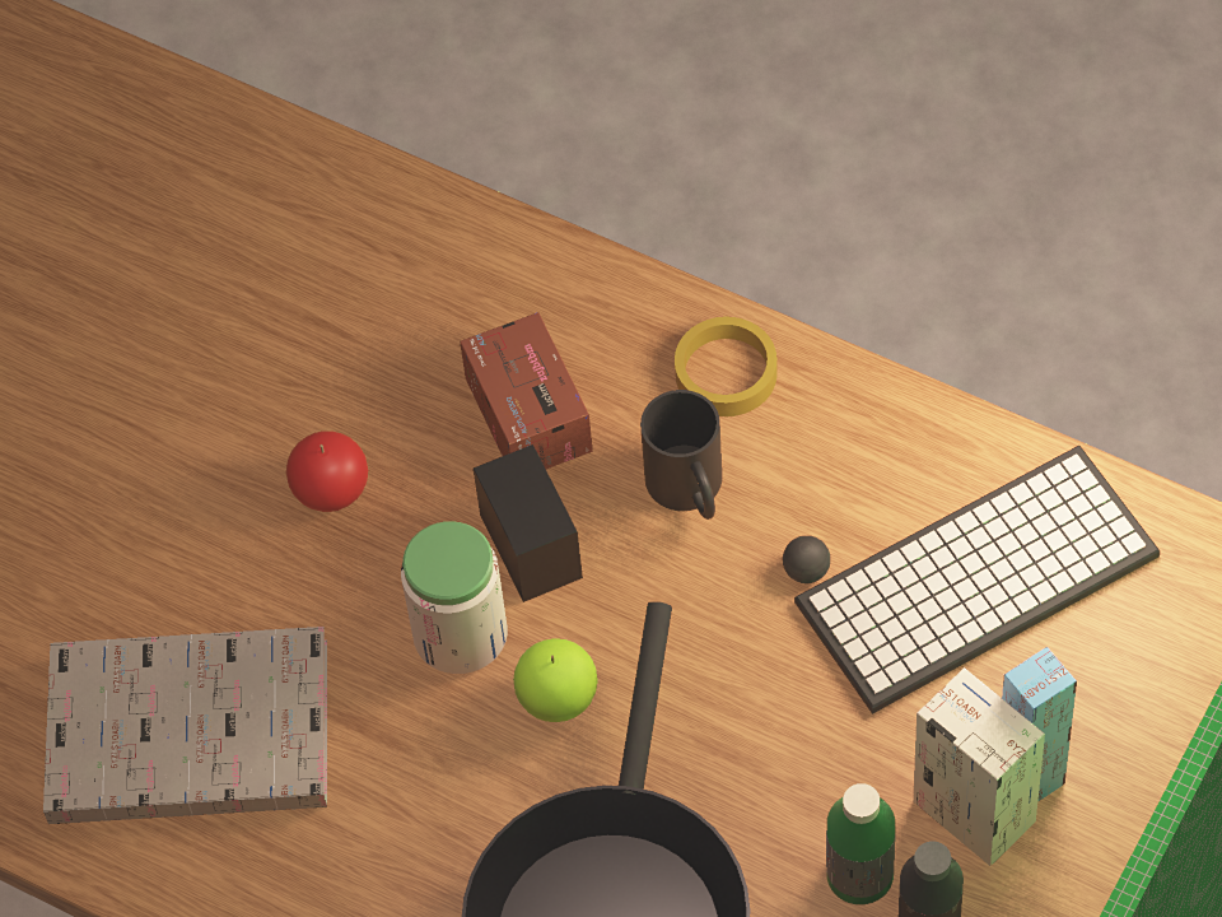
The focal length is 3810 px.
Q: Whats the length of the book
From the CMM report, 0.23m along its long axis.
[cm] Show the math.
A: True size = 23.0 cm (as stated)
There's nothing to calculate: the length is 23.0 cm.
